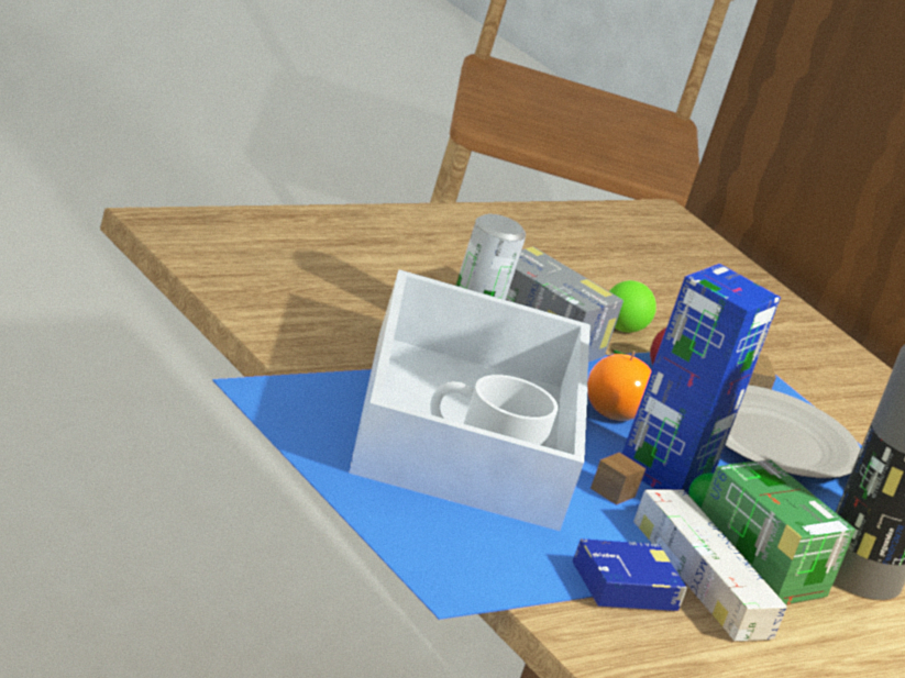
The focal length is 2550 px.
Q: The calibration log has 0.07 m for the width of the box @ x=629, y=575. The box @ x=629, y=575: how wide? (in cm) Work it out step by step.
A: Actual size ≈ 7.0 cm, as given
Answer: 7.0 cm
